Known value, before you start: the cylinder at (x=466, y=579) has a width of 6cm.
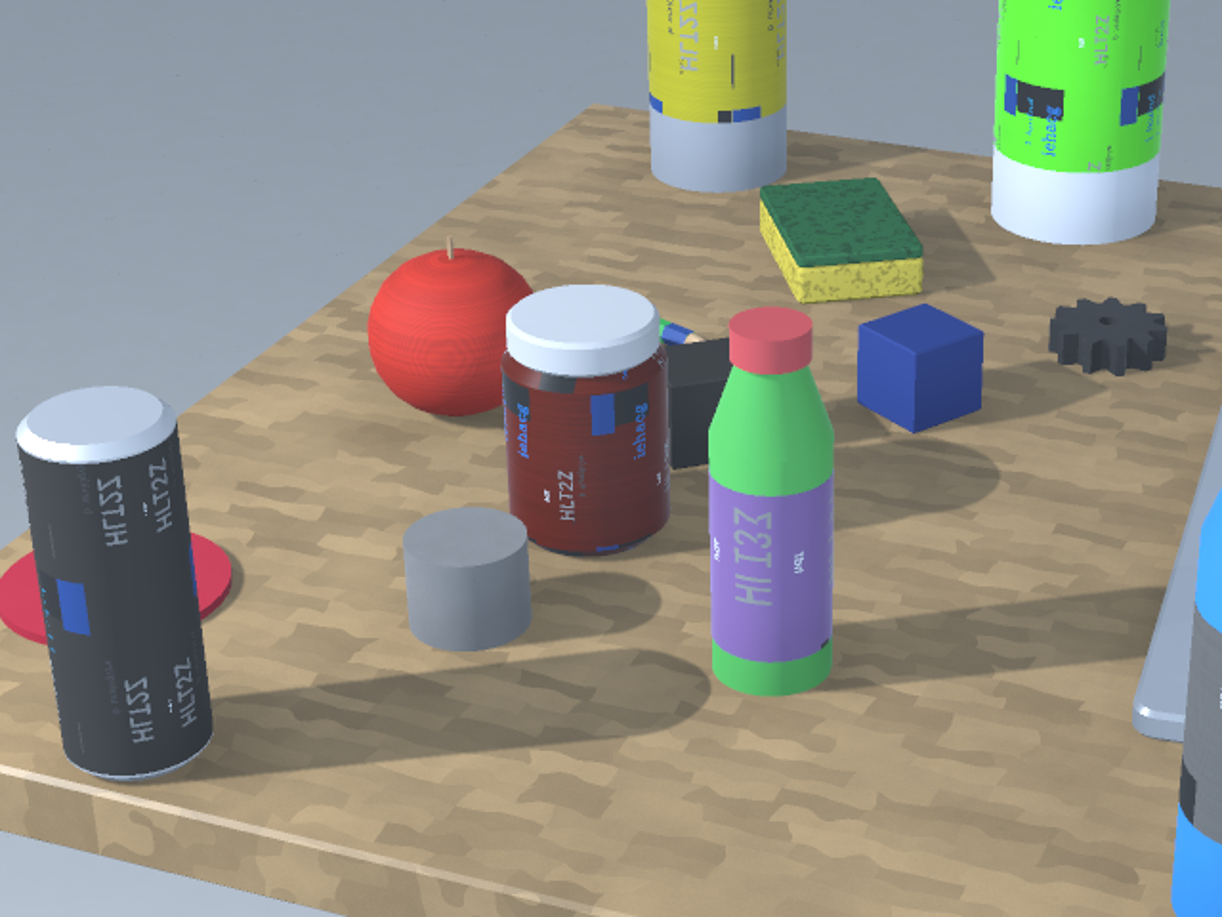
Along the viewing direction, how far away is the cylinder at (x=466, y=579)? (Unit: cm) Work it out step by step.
True size ≈ 6.0 cm (given)
Endpoints: (407, 582), (527, 576)
Apparent size = √((527 - 407)² + (582 - 576)²) = 120 px
Focal length ≈ 2630 px
Depth = focal length · true size / apparent size = 2630 · 6.0 / 120 = 131.5 cm
